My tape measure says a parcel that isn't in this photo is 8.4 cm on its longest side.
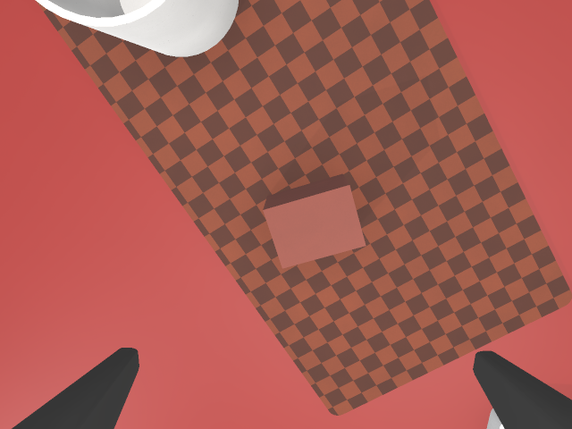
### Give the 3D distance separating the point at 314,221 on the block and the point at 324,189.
2.1 cm

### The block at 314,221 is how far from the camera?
24 cm

